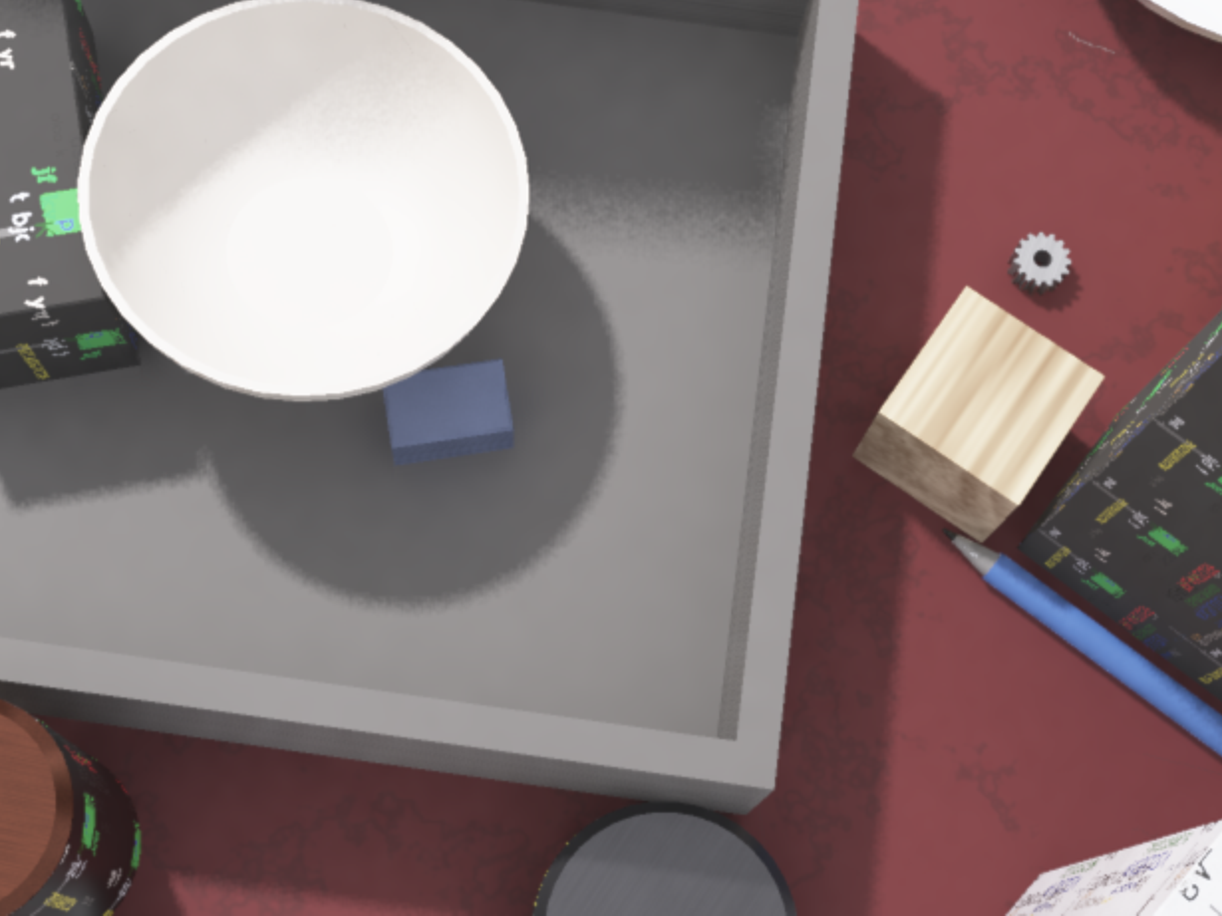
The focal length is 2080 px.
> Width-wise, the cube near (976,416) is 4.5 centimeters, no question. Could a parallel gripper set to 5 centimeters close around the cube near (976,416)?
yes
